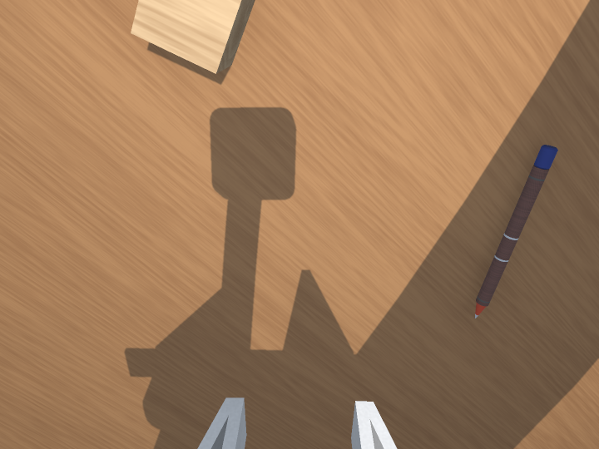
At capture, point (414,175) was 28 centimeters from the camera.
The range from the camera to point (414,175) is 28 centimeters.
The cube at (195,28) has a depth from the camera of 20.1 centimeters.
